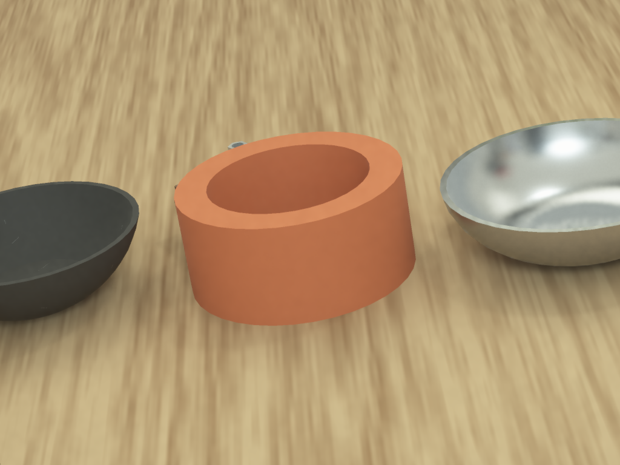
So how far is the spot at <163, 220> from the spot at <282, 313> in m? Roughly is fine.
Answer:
Approx. 0.15 meters.
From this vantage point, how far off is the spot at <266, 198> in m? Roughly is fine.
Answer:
Approx. 0.89 meters.
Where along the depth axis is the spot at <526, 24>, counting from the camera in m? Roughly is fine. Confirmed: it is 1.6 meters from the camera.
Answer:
1.6 meters.
